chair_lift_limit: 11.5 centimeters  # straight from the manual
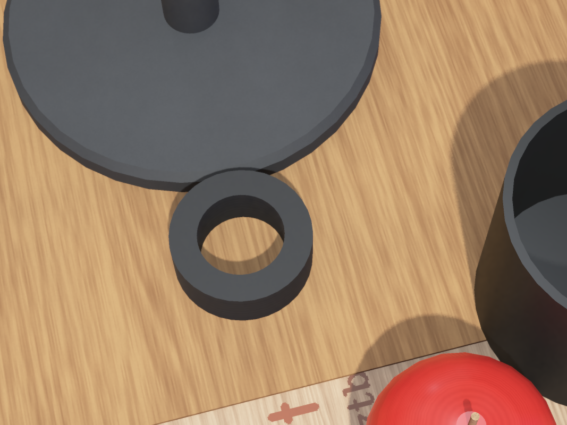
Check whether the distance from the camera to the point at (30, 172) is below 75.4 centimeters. Yes.
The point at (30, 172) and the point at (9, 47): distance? Approx. 5.2 centimeters.
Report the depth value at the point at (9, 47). Approx. 50 centimeters.
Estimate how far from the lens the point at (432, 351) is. Approx. 45.6 centimeters.
